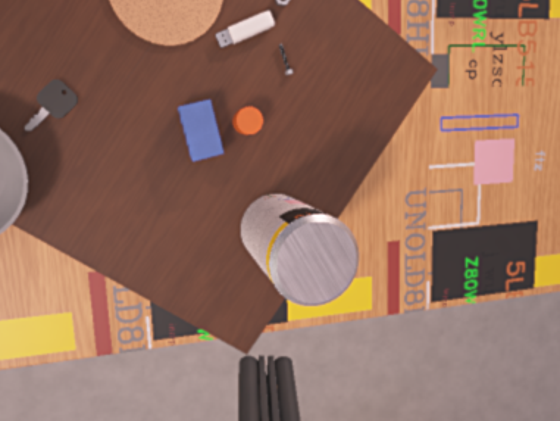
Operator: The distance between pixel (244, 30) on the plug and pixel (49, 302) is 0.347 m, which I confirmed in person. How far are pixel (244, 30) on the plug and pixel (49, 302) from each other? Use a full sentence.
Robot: Between pixel (244, 30) on the plug and pixel (49, 302), the distance is 0.347 m.
